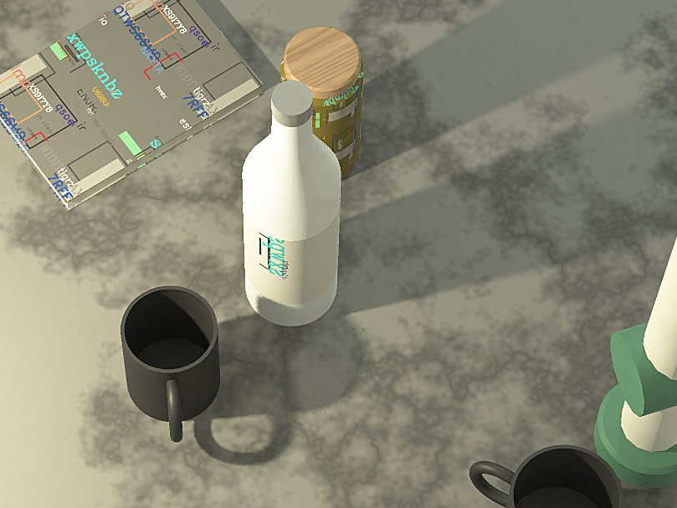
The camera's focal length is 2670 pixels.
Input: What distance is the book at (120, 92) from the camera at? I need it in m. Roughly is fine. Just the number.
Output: 2.3
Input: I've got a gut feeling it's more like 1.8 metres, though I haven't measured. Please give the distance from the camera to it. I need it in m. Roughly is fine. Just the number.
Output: 2.3
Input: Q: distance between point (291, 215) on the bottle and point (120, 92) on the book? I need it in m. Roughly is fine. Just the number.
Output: 0.3
